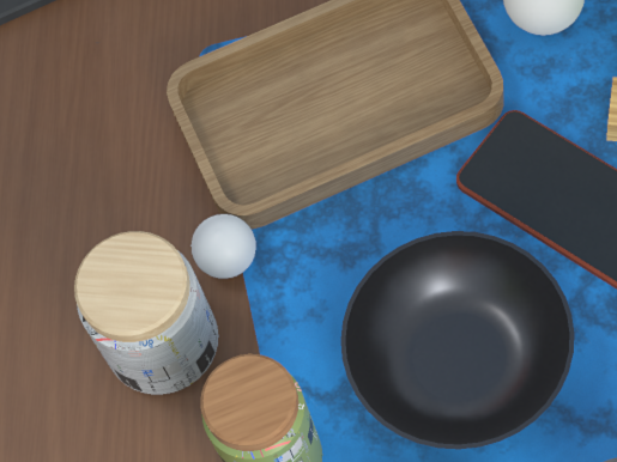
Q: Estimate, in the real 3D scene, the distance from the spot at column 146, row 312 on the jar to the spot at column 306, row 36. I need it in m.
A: approx. 0.281 m
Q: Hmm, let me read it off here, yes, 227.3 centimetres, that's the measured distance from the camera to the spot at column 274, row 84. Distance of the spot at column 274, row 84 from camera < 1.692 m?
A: no
